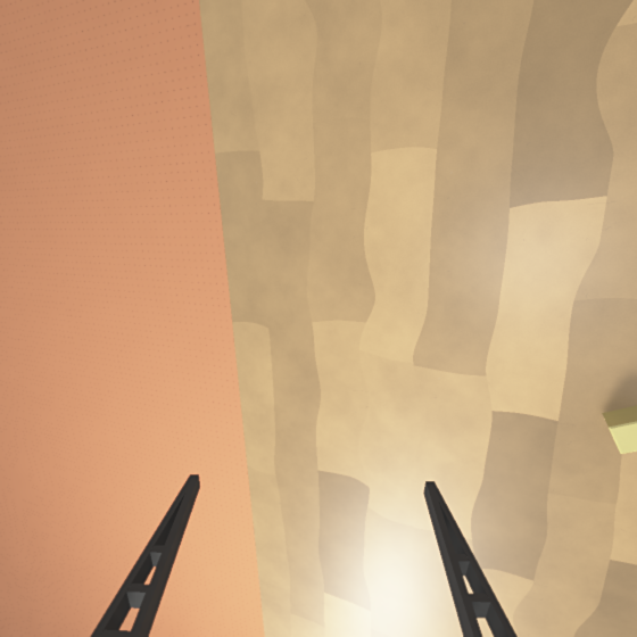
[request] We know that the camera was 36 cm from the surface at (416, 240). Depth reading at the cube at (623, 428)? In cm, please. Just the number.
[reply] 31.5
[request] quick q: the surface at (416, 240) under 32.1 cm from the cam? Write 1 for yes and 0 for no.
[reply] 0
